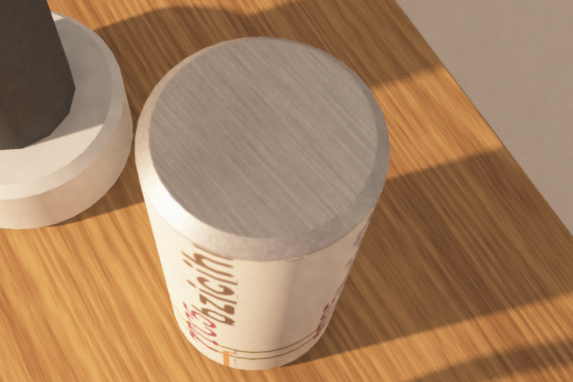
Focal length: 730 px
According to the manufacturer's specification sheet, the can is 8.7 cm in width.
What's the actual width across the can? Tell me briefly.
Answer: In reality, the can is 8.7 cm wide.
